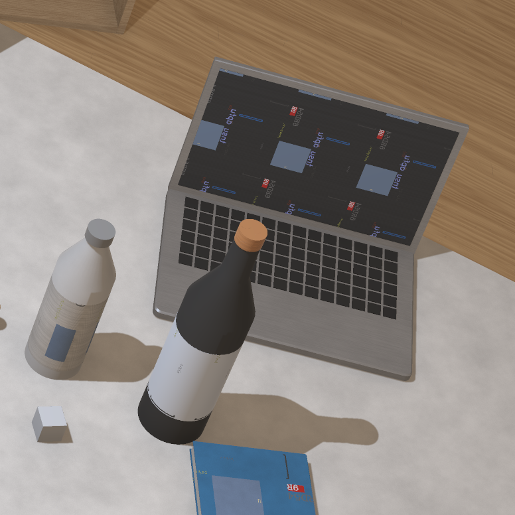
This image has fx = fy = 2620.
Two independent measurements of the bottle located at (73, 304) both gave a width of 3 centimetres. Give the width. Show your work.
True span ≈ 3.0 cm (given)
Answer: 3.0 cm
